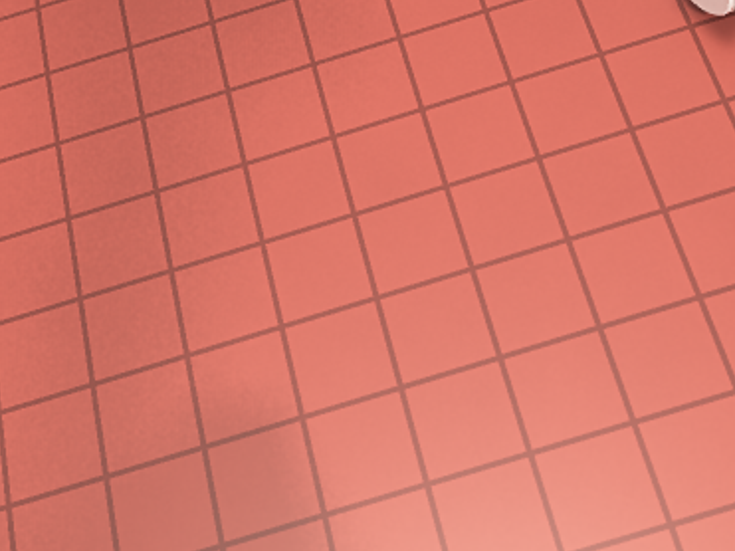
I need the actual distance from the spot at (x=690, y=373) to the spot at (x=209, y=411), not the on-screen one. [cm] 7.7
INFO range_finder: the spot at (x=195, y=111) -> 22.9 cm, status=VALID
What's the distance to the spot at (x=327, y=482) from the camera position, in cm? 19.4
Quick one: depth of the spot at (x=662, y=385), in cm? 19
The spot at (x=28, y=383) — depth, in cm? 21.2
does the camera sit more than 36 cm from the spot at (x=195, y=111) No
